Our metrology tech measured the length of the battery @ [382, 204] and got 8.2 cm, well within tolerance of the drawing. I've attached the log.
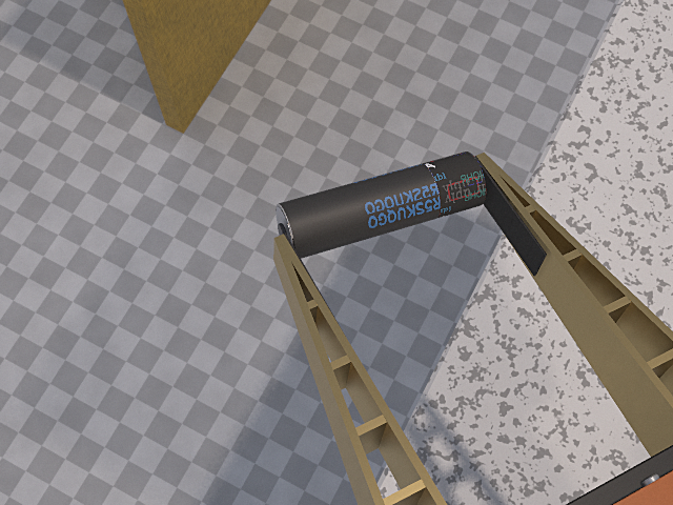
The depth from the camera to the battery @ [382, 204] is 34.8 cm.
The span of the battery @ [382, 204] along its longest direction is 8.2 cm.
